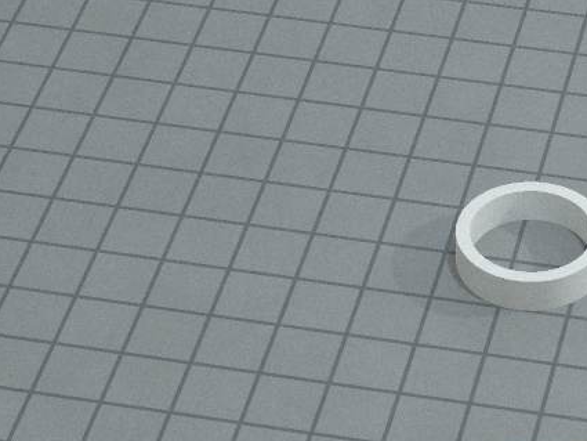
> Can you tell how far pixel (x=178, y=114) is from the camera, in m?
That's 1.88 meters.
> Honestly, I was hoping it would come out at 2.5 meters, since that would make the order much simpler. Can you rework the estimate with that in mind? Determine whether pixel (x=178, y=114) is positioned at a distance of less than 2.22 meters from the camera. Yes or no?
Yes.
